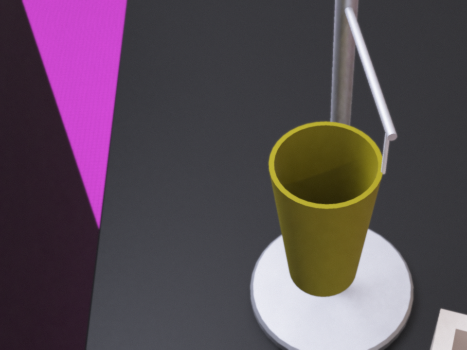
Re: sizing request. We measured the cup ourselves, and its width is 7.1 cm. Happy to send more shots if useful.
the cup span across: 7.1 cm.
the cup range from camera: 60.7 cm.
